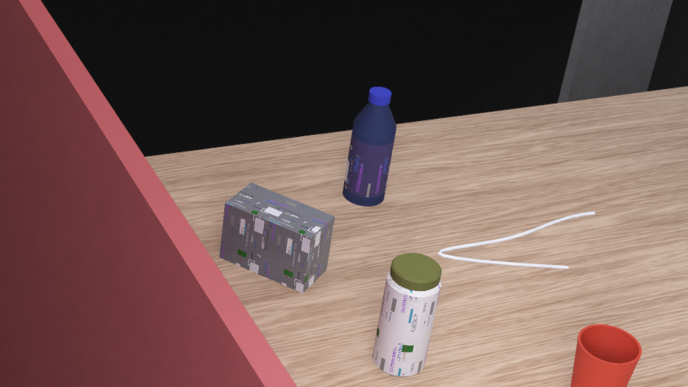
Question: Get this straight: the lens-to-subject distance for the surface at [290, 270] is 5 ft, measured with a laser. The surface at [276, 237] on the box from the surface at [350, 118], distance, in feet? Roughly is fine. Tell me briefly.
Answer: I get 7 ft.

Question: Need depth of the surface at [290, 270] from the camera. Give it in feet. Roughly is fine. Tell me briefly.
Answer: Using the given value, 5 ft.

